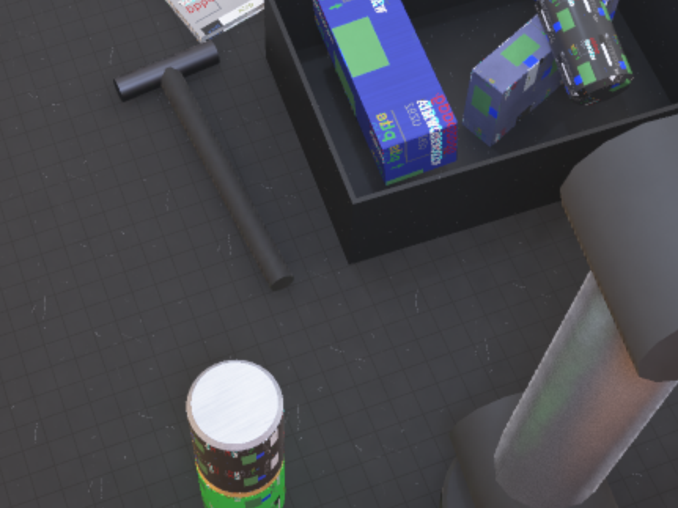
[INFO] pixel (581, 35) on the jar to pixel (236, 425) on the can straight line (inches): 20.6
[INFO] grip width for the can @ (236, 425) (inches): 2.7
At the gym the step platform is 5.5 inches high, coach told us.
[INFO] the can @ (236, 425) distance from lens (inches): 42.2
